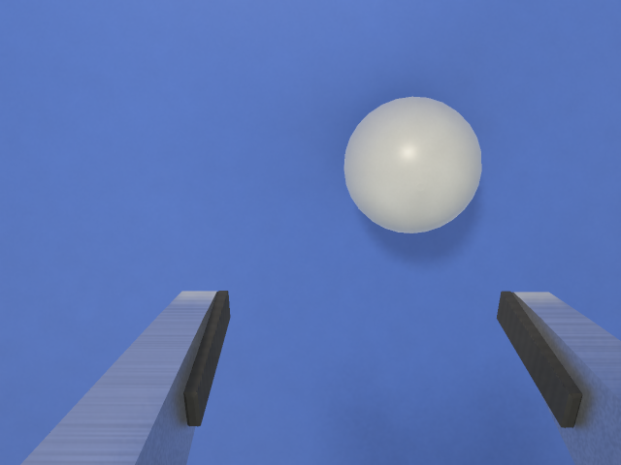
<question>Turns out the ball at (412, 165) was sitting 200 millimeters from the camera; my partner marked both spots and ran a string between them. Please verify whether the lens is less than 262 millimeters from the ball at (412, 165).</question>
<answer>Yes.</answer>
